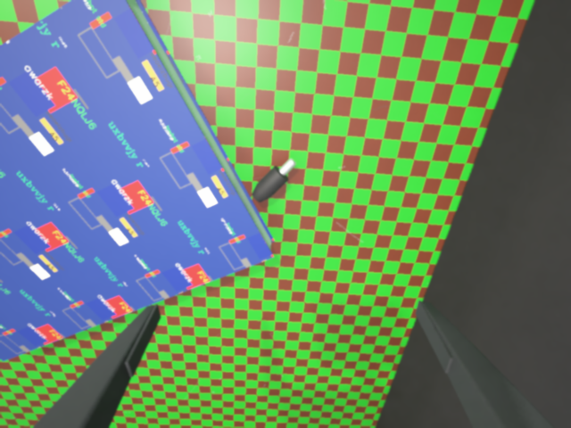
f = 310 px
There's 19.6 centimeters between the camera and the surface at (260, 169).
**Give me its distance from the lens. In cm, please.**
19.6 centimeters

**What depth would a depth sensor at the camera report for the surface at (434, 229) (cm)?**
21.7 centimeters

